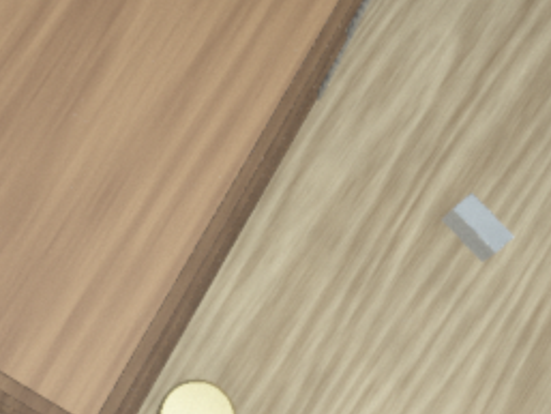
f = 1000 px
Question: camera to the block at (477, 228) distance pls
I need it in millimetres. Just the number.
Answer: 1174

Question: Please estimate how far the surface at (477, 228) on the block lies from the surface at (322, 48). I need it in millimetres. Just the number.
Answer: 508

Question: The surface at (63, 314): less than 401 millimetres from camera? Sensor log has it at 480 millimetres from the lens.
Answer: No.

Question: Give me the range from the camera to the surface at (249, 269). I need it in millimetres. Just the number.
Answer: 1157

